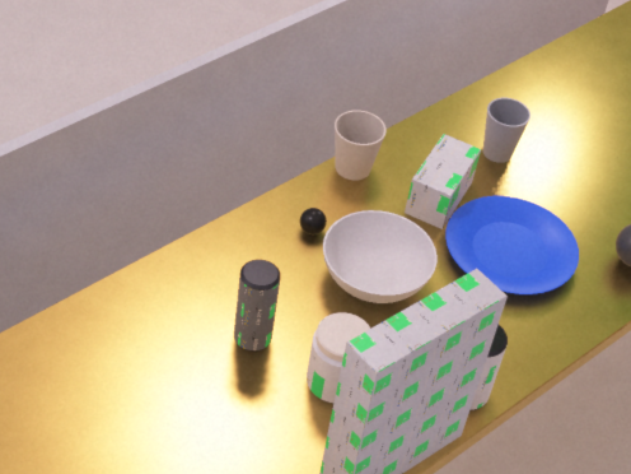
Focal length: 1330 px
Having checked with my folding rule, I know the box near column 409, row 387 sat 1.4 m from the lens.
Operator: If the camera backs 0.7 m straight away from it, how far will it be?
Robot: 2.1 m
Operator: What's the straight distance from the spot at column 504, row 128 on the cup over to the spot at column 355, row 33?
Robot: 0.34 m
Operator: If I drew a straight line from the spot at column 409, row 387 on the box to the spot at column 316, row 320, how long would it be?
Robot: 0.32 m
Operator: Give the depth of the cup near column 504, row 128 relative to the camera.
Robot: 1.89 m
